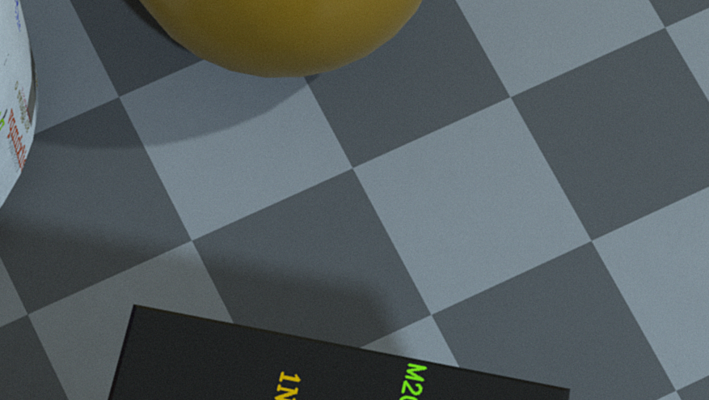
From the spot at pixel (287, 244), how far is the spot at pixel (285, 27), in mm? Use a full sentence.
In the real scene, the spot at pixel (287, 244) and the spot at pixel (285, 27) are separated by 51 millimeters, point to point.
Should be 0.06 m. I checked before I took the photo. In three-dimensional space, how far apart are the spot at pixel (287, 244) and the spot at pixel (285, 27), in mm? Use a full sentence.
The straight-line distance between the spot at pixel (287, 244) and the spot at pixel (285, 27) is 60 millimeters.
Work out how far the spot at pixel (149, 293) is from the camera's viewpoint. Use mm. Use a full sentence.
The spot at pixel (149, 293) sits 775 millimeters from the camera.
